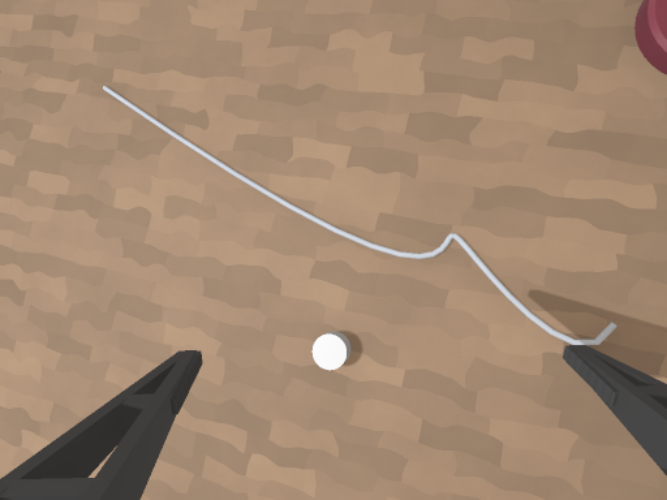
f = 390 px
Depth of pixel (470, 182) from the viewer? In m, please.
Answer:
Around 0.305m
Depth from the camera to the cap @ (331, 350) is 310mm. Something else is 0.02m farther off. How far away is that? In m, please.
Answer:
0.33m
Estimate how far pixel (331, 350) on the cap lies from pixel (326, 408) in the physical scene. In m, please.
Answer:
Around 0.055m
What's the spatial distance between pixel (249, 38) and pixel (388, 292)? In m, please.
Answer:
Around 0.274m
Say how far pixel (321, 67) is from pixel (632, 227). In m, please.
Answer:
Around 0.284m
